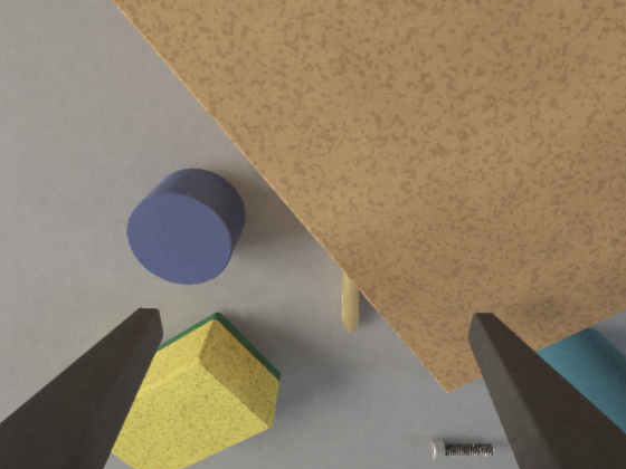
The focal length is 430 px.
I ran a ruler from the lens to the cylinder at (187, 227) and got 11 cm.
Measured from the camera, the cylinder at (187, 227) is 11 cm away.
